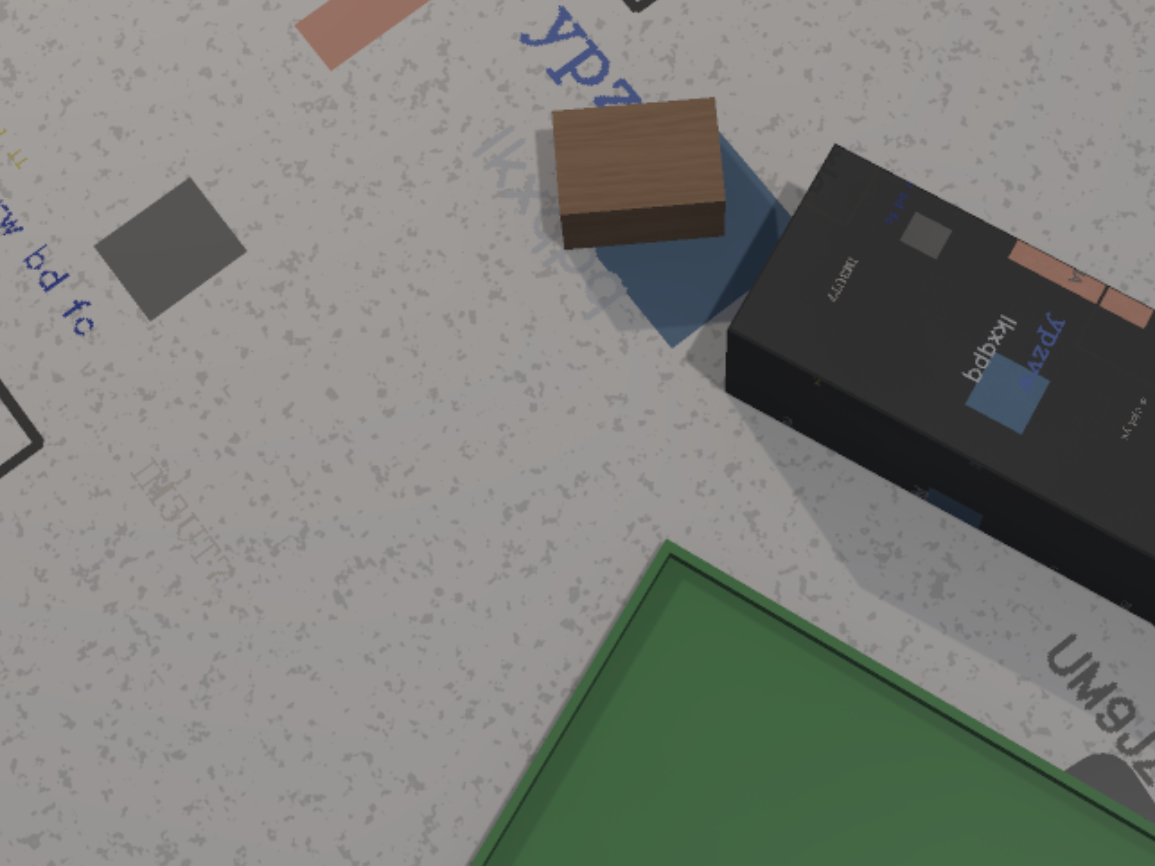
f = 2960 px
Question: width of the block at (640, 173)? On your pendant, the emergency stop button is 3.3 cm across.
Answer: 5 cm.

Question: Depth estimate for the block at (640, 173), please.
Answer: 89.5 cm.

